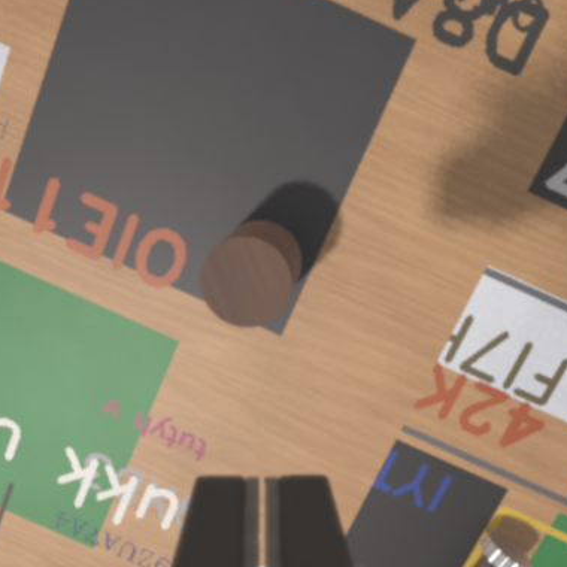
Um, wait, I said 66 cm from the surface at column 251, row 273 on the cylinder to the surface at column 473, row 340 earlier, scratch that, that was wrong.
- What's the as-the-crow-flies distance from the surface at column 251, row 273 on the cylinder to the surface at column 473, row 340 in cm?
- 6.7 centimeters
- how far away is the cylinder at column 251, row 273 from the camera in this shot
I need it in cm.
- 18.6 centimeters
